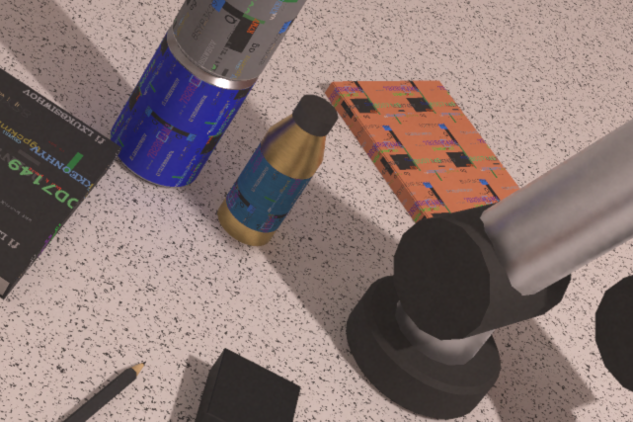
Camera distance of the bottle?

1.41 m

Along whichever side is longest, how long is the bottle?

0.13 m

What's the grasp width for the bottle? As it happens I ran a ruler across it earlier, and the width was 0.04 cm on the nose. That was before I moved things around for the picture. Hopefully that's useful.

About 0.04 m, going by the photo. Is 0.04 cm a typo?

